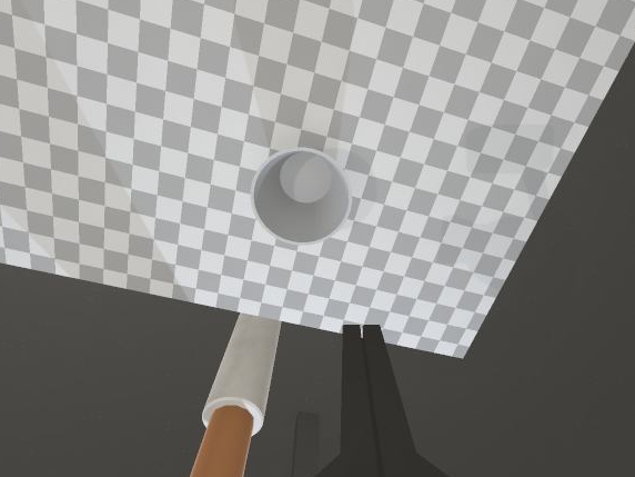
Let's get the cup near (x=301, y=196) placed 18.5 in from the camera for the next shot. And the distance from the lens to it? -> 14.9 in
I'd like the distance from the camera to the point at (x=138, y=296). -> 54.9 in
